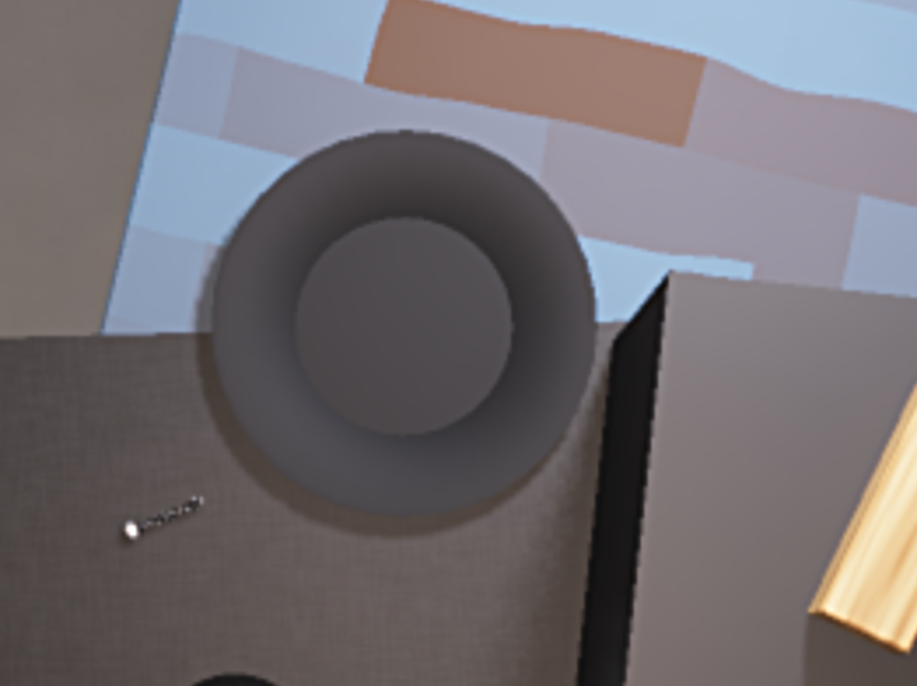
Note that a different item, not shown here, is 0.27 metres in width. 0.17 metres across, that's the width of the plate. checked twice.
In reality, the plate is 0.17 metres wide.
